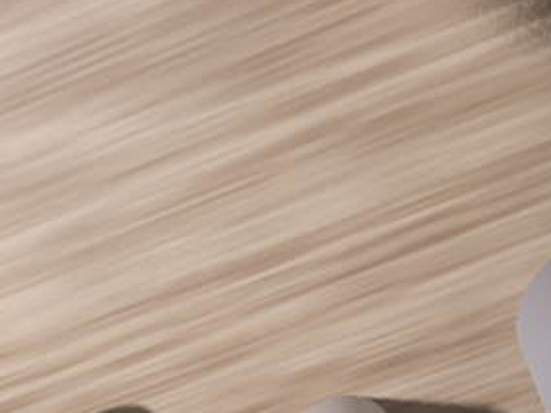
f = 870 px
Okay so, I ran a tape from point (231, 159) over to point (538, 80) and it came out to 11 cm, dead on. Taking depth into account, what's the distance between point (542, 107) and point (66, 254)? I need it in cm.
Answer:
17.8
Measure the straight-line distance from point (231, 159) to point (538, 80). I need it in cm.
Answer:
11
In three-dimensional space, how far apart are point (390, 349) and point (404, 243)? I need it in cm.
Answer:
4.5
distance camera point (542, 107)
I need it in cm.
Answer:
32.1
